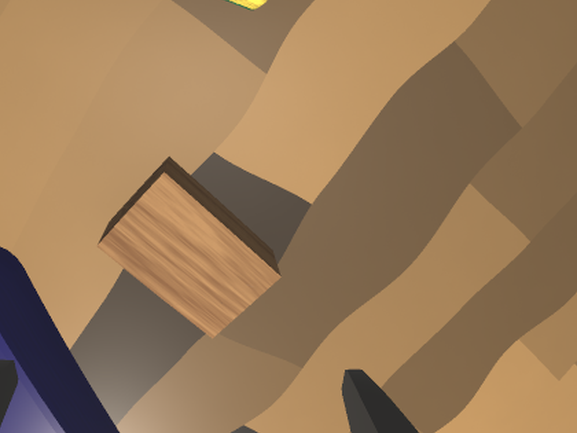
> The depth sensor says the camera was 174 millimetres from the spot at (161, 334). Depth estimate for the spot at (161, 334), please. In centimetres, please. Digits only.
17.4
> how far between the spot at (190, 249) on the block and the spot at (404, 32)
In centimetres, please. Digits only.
9.6
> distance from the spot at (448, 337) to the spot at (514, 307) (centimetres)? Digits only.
3.3
